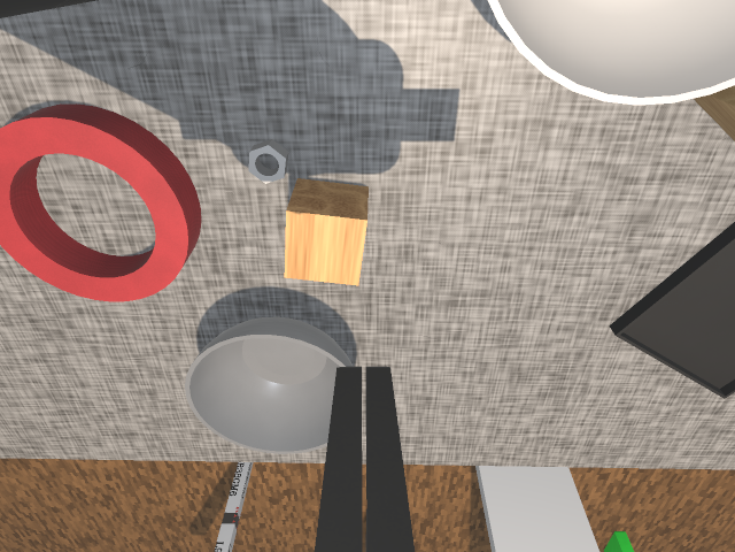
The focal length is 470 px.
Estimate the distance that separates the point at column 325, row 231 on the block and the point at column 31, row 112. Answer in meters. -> 0.169m
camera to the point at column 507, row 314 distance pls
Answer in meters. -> 0.322m
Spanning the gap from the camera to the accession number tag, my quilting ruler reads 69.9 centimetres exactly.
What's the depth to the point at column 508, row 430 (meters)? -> 0.392m
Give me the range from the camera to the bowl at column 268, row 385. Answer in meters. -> 0.355m
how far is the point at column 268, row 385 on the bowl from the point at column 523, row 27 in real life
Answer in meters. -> 0.282m
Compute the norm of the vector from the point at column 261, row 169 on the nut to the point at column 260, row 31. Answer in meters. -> 0.068m
